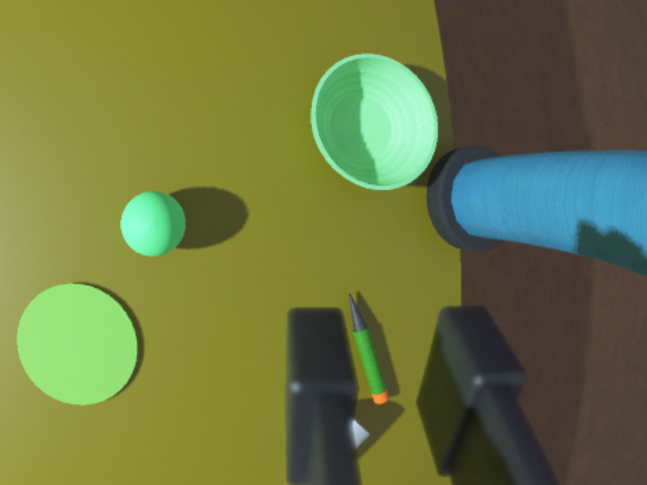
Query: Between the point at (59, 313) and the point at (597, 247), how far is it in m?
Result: 0.343
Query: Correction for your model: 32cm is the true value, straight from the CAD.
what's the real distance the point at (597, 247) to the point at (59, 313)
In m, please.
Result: 0.32
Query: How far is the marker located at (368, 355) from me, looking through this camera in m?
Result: 0.325
